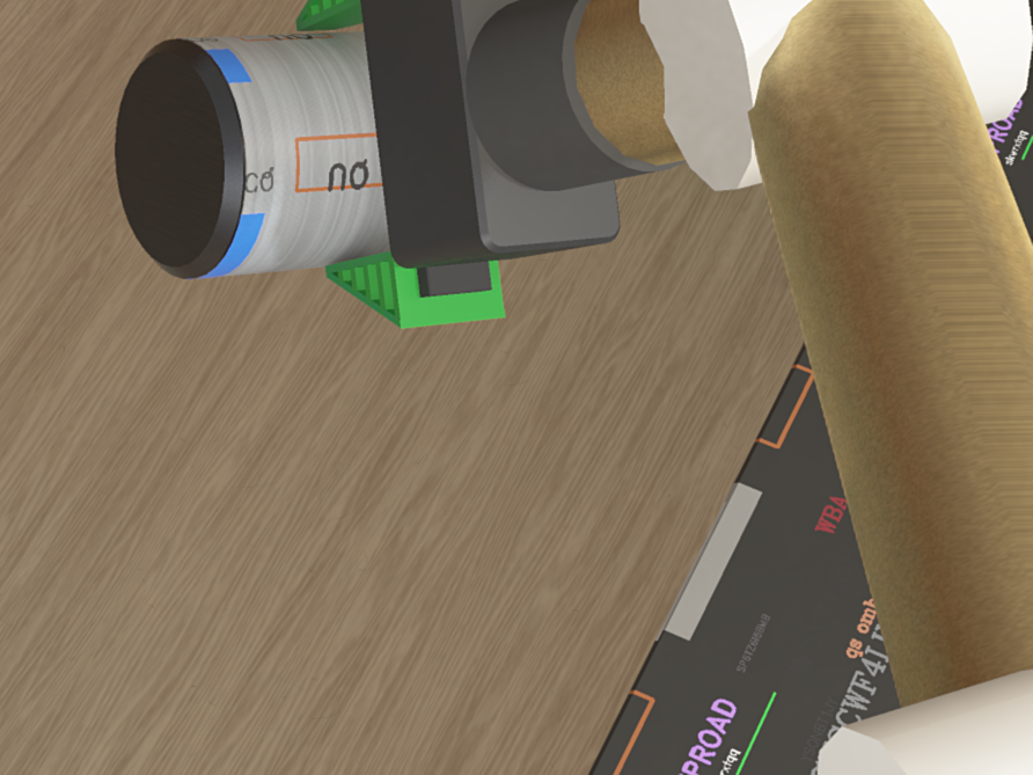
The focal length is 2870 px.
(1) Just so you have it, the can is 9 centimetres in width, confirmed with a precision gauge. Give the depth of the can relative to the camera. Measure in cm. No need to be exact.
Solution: The camera is 90 centimetres from the can.
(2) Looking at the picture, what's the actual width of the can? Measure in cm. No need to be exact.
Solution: You said it's 9 centimetres.
